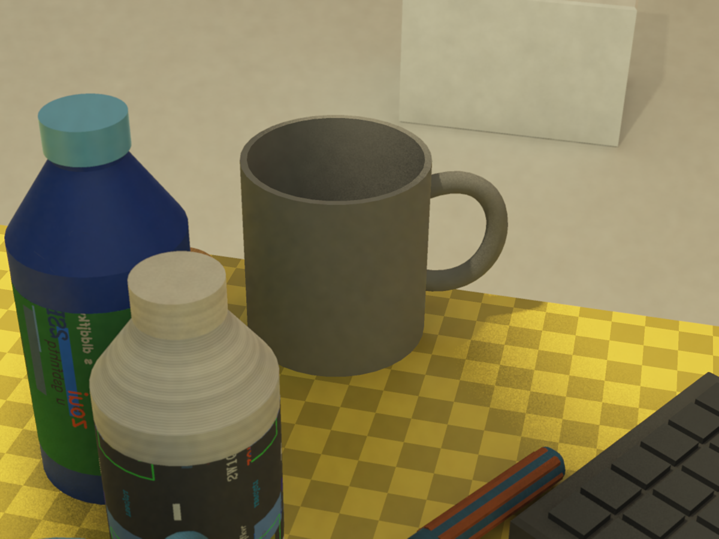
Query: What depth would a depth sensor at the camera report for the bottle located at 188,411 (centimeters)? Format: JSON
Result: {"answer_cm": 37.3}
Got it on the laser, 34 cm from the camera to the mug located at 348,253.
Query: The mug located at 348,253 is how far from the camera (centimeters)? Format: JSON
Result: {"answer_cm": 34}
